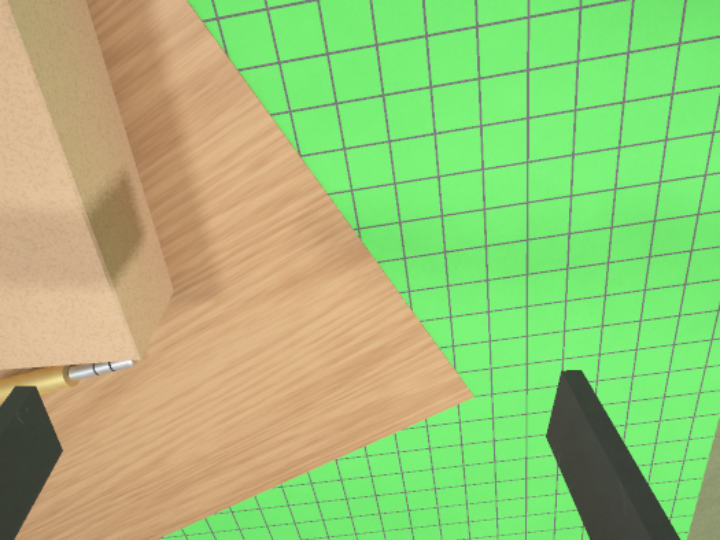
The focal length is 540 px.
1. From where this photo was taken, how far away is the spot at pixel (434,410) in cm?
25.7 cm
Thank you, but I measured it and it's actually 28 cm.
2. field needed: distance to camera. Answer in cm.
28 cm
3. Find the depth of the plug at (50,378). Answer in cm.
24.8 cm
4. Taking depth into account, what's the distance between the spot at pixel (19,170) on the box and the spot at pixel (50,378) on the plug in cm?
12.8 cm
